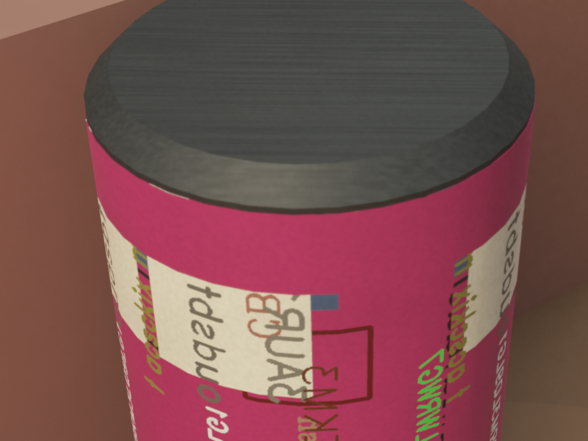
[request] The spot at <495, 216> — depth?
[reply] ~6.7 in
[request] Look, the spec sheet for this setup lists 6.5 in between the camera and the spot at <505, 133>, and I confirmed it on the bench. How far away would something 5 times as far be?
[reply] 32.5 in
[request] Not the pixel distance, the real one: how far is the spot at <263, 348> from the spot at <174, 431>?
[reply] ~1.2 in
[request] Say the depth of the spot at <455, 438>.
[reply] ~7.5 in
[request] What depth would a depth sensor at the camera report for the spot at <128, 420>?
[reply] ~9.8 in
